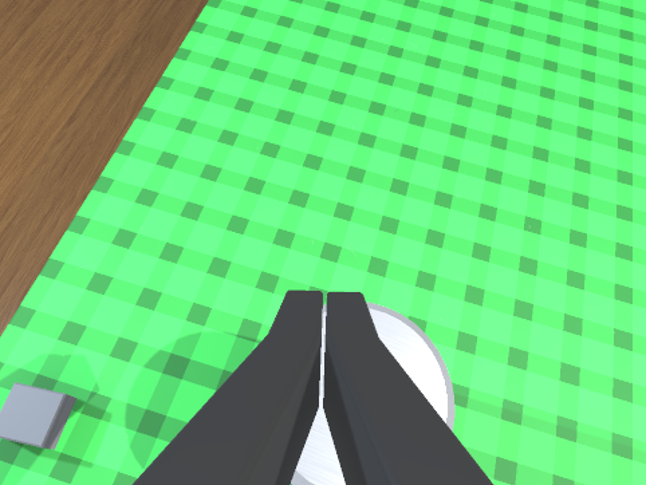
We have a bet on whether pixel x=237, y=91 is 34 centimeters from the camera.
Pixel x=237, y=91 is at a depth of 38 centimeters.
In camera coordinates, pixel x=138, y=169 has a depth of 34 centimeters.
